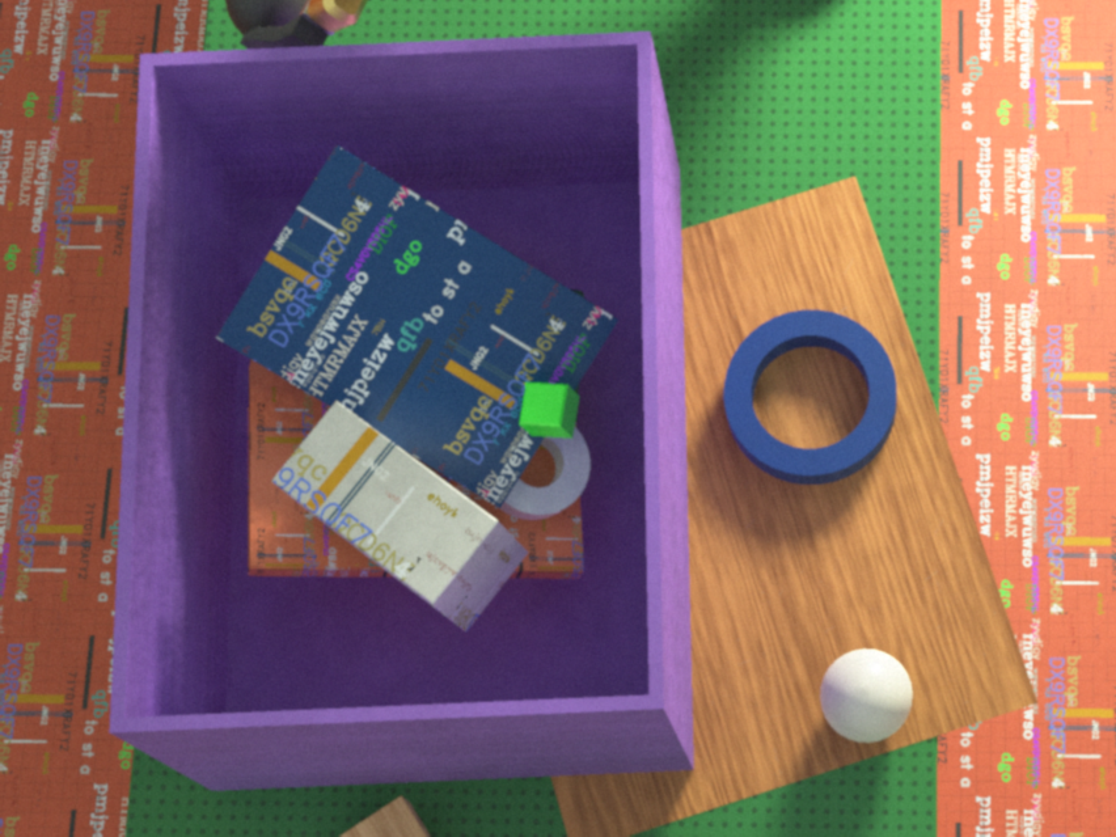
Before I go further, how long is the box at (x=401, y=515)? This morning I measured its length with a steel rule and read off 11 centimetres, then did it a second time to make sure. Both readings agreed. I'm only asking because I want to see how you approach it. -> 11 centimetres
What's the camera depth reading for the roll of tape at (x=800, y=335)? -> Around 130 centimetres
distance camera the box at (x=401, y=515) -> Around 114 centimetres
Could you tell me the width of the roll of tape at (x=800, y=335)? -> Around 9 centimetres
